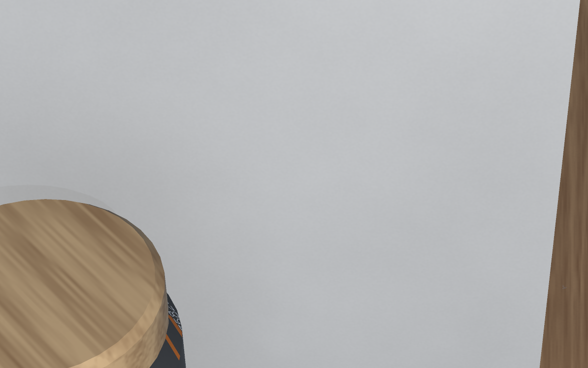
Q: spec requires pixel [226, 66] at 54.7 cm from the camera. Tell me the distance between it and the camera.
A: 37.7 cm.
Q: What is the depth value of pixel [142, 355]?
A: 34.8 cm.
